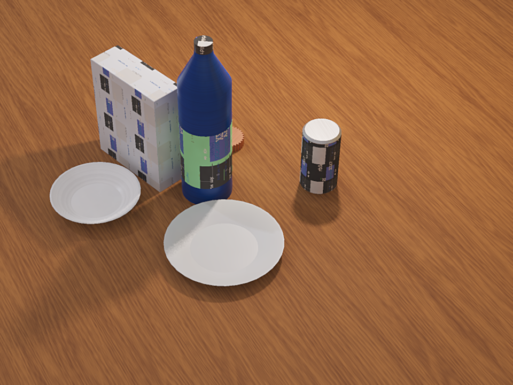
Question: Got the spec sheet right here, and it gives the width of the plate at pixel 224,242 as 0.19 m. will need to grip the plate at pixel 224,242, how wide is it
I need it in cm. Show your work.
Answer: Physical size: about 19.0 cm (your figure)
Answer: 19.0 cm
